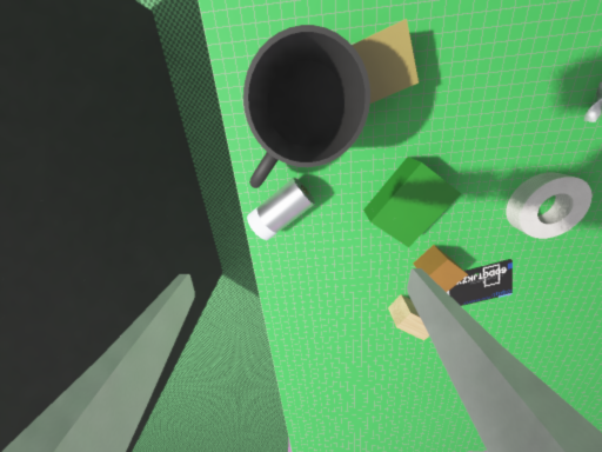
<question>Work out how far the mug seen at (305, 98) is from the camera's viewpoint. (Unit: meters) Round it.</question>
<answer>0.22 meters</answer>
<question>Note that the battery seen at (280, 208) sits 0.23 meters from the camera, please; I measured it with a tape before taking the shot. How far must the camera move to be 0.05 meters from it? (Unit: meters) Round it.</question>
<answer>0.18 meters</answer>
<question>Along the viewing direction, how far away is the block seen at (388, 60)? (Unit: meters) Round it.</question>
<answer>0.17 meters</answer>
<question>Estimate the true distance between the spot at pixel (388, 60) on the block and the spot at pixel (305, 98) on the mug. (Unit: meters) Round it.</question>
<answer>0.07 meters</answer>
